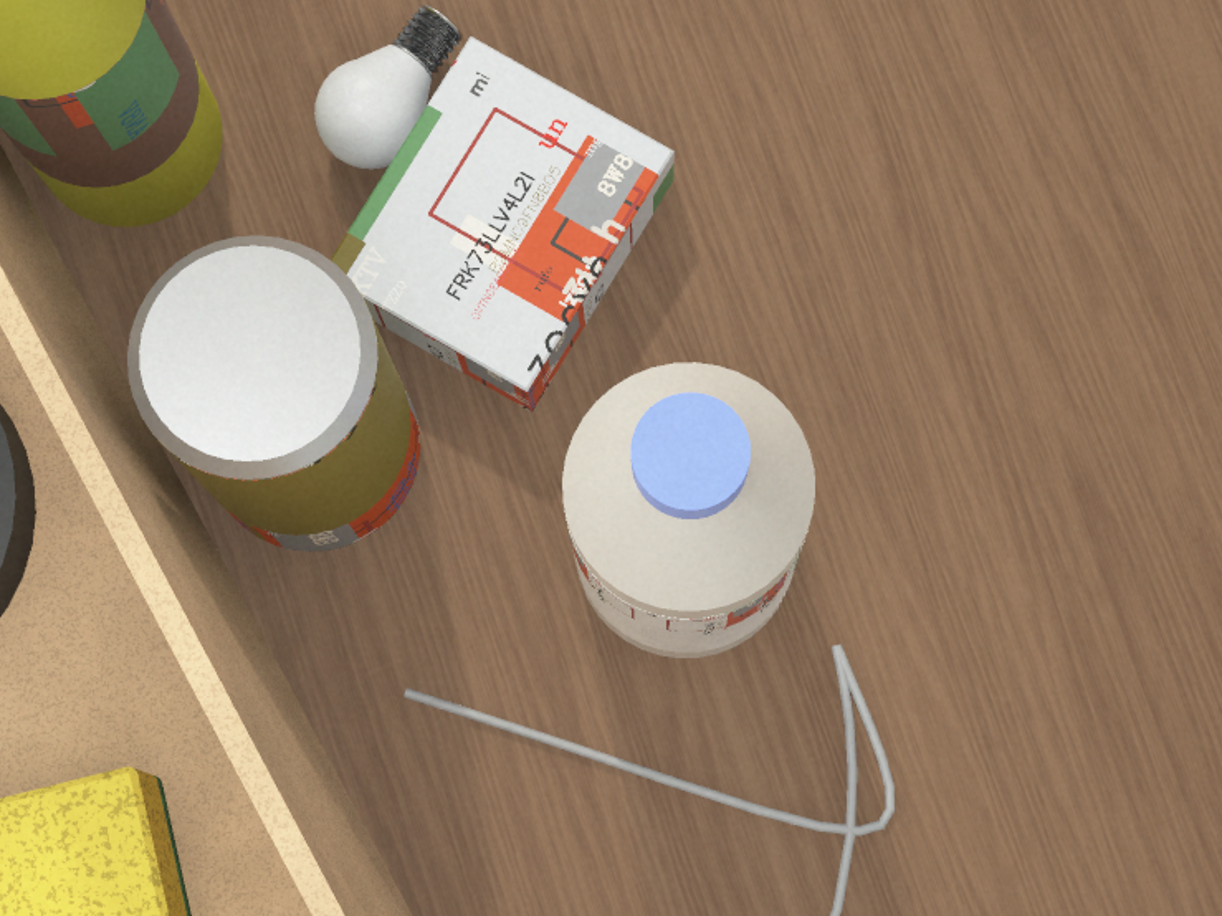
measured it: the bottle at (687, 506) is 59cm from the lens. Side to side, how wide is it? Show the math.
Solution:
Depth: about 59.0 cm, as given
Edges: (566, 510), (812, 510)
Size in the image = 812 - 566 = 246 px
Focal length: about 2420 px
Actual size = depth * size in the image / focal length = 59.0 * 246 / 2420 = 6.0 cm
